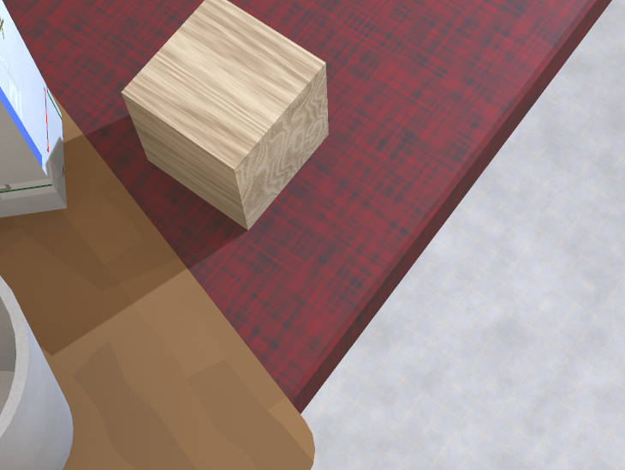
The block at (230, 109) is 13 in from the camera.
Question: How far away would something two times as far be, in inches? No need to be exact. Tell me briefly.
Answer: Going by the figure you gave, it's 26 in.

